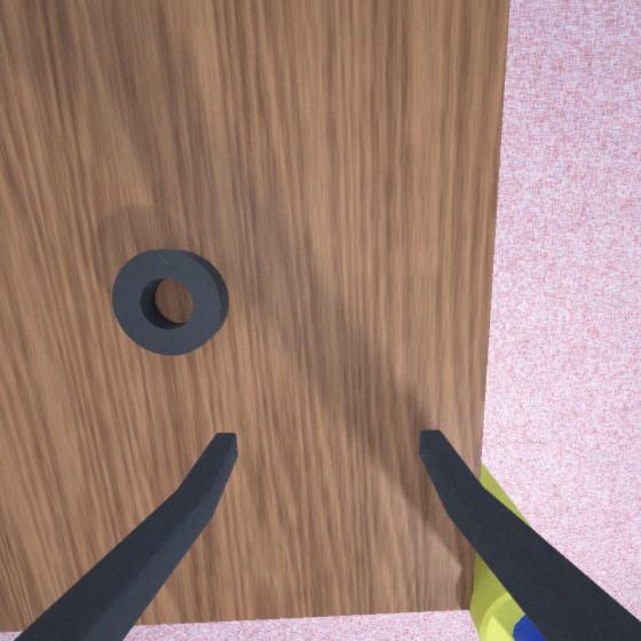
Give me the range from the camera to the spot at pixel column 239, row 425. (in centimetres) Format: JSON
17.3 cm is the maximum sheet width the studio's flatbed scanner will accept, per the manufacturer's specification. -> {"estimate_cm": 23.7}
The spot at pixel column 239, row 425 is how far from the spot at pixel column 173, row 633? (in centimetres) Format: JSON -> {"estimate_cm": 190}
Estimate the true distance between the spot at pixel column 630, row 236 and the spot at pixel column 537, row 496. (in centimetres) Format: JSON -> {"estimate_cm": 103.6}
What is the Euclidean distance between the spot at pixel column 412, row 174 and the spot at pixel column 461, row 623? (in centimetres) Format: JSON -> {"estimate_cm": 200.2}
